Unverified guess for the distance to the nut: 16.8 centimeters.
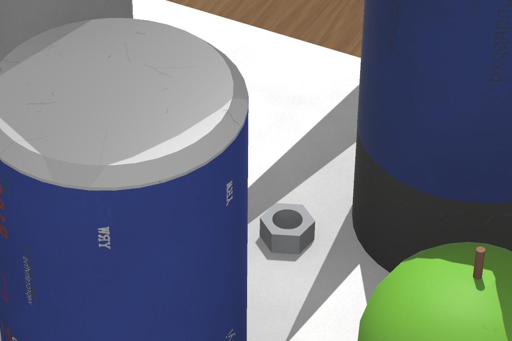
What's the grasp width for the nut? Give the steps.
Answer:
Distance from the camera ≈ 56.8 cm
Edges: (259, 226), (314, 230)
Size in pixels = √((314 − 259)² + (230 − 226)²) = 55 px
Focal length ≈ 1700 px
Physical size = distance from the camera × size in pixels / focal length = 56.8 × 55 / 1700 = 1.8 cm
